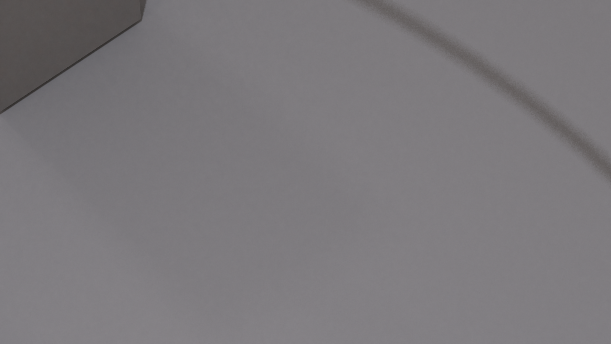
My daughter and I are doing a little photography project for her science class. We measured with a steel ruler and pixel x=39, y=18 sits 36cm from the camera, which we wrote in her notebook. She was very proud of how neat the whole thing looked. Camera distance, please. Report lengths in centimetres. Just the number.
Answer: 36
